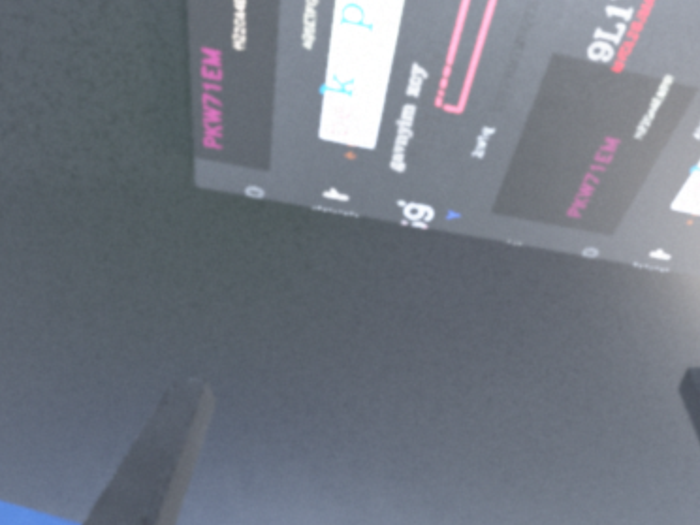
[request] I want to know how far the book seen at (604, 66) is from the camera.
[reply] 15.5 cm
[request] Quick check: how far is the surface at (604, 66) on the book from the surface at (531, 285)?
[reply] 10.6 cm
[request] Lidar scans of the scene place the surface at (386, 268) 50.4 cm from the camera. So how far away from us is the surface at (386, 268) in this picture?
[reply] 50.4 cm
